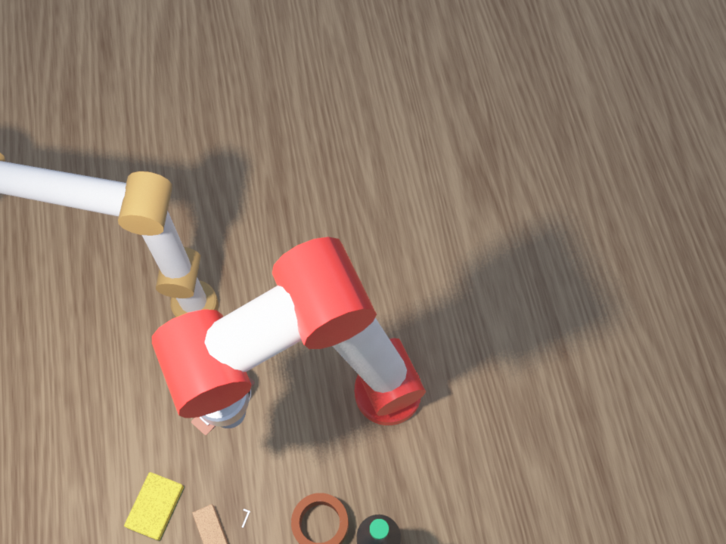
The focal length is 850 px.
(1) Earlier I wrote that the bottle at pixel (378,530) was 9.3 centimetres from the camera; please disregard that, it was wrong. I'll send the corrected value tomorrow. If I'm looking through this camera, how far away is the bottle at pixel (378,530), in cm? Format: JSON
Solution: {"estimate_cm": 134.6}
